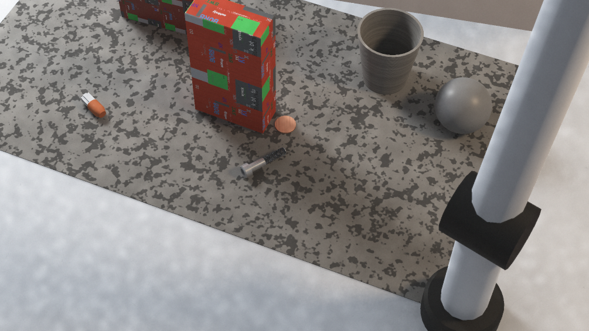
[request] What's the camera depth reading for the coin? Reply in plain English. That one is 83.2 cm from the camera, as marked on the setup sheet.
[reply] That's 83.2 cm.
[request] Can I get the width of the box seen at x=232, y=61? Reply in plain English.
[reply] 7.1 cm wide.
